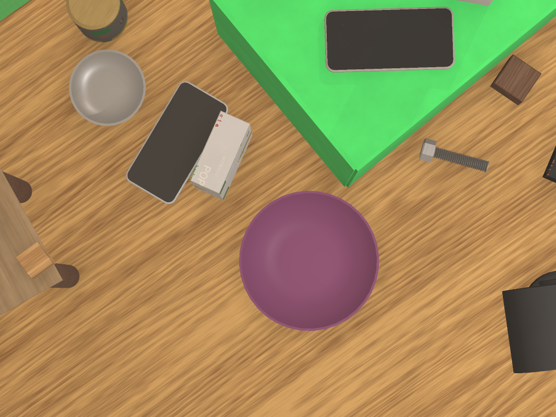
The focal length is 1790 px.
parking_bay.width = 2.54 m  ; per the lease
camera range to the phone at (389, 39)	1.99 m.
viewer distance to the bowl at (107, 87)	2.31 m.
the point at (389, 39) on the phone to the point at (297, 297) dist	0.44 m.
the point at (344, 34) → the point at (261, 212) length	0.35 m.
